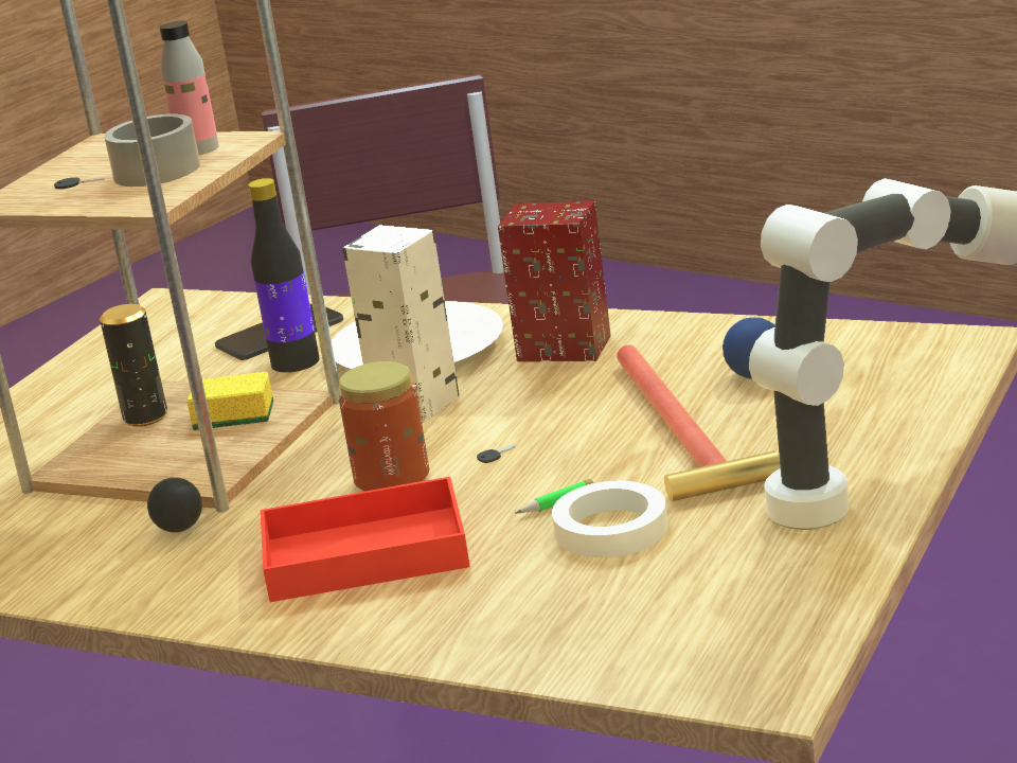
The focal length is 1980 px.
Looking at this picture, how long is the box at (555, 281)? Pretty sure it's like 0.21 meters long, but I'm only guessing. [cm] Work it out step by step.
Depth ≈ 226.4 cm
Opposite edges: (544, 202), (564, 360)
Apparent size = √((564 - 544)² + (360 - 202)²) = 159 px
True size = depth · apparent size / focal length = 226.4 · 159 / 1980 = 18.2 cm
